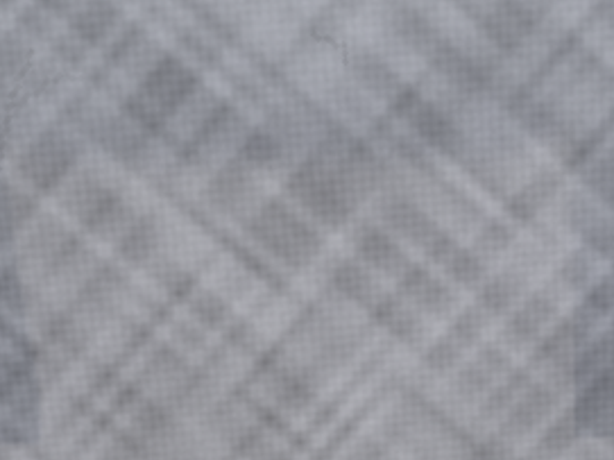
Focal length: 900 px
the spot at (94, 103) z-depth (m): 0.1
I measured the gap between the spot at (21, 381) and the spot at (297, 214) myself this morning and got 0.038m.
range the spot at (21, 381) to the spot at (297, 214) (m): 0.038
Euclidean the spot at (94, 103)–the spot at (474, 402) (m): 0.057
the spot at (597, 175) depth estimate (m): 0.107
